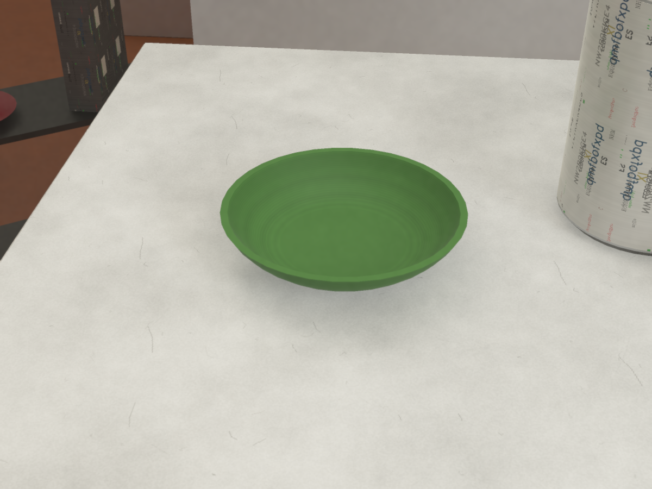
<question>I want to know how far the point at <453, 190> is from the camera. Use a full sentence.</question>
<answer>The z-distance from the camera to the point at <453, 190> is 38.2 cm.</answer>
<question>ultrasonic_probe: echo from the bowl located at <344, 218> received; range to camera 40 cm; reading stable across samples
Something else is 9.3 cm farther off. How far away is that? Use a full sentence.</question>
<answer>That comes to 49.3 cm.</answer>
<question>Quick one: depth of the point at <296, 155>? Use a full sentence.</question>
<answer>In camera coordinates, the point at <296, 155> has a depth of 41.1 cm.</answer>
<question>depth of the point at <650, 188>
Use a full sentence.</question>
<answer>The depth of the point at <650, 188> is 36.3 cm.</answer>
